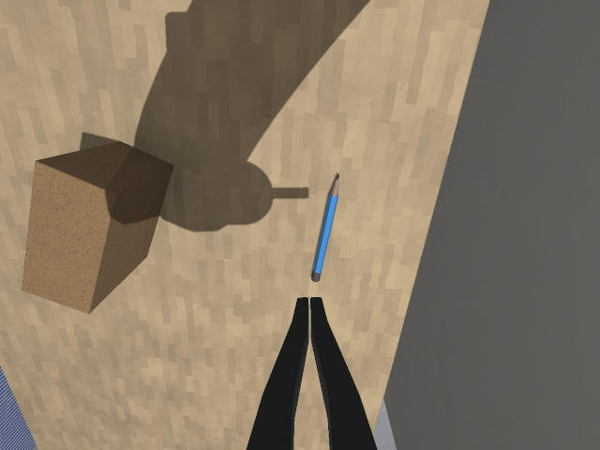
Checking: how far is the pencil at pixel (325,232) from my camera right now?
12 in
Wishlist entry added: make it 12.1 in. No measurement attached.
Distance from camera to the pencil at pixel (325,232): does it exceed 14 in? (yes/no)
no
